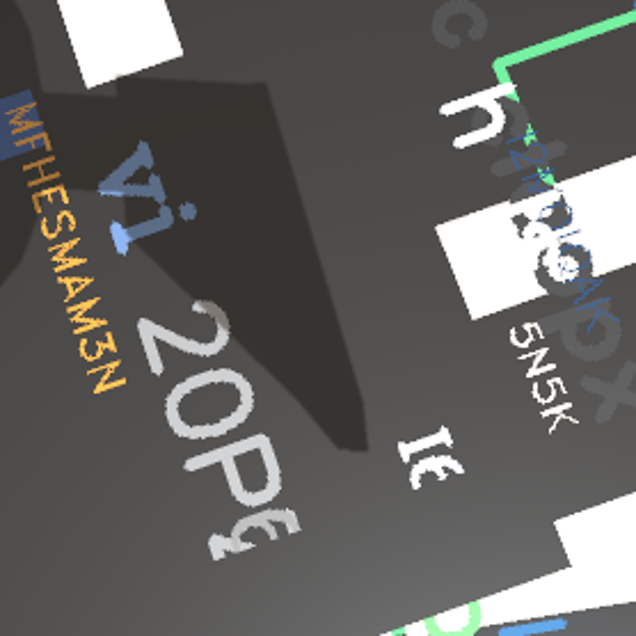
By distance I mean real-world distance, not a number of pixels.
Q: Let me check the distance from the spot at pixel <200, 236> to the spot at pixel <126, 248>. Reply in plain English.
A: I get 0.012 m.
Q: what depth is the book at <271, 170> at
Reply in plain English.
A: Maybe 0.149 m.
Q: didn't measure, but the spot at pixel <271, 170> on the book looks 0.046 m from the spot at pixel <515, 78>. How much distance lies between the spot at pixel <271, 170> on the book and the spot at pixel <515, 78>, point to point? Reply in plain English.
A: approx 0.044 m
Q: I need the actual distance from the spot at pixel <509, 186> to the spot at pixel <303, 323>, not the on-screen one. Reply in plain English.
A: roughly 0.041 m
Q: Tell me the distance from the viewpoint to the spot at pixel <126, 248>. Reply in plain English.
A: Approximately 0.147 m.
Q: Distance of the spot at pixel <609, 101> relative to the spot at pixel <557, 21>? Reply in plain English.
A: It comes to 0.016 m.
